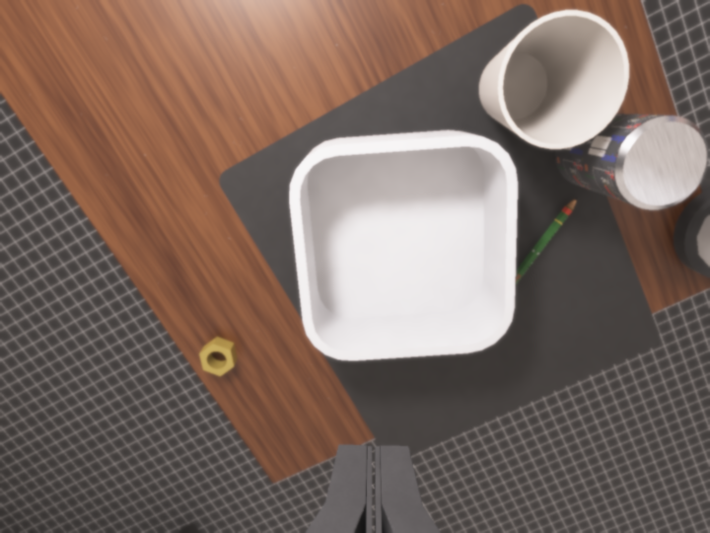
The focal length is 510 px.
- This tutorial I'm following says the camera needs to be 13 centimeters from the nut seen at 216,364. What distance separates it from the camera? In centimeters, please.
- About 53.3 cm.
